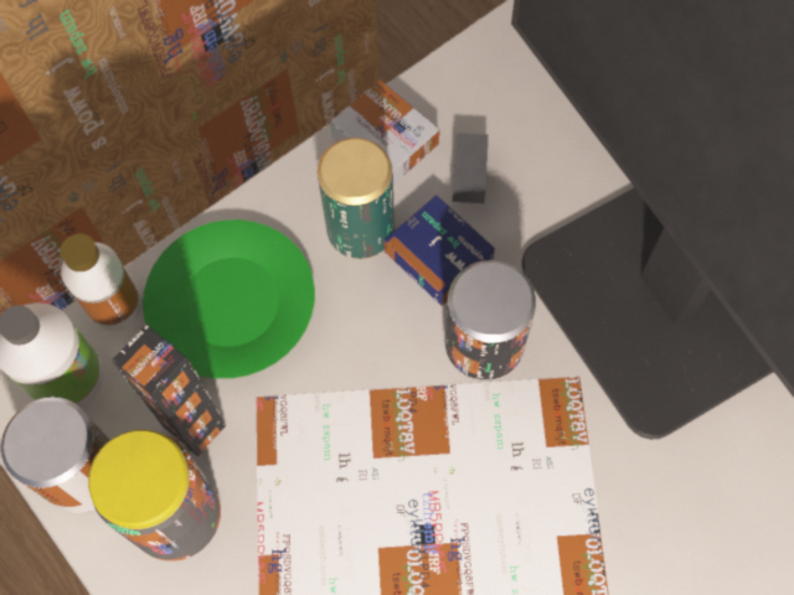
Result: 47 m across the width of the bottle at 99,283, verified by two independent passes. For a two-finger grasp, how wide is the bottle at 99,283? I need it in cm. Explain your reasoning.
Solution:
47 m can't be right, so I'll go by the picture.
Distance ≈ 95.2 cm
Edge pixels: (75, 297), (121, 266)
Size in pixels = √((121 − 75)² + (297 − 266)²) = 55 px
Focal length ≈ 1100 px
Actual size = distance × size in pixels ÷ focal length = 95.2 × 55 ÷ 1100 = 4.8 cm
